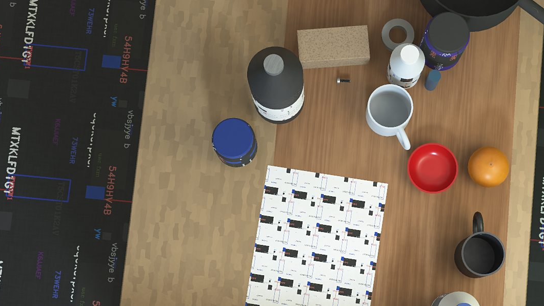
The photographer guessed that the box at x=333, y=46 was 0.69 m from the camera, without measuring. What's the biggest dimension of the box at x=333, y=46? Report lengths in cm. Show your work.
Depth ≈ 217.4 cm
Endpoints: (298, 49), (368, 44)
Span in the image = √((368 − 298)² + (49 − 44)²) = 70 px
Focal length ≈ 1270 px
True span = depth × span in the image ÷ focal length = 217.4 × 70 ÷ 1270 = 12.0 cm
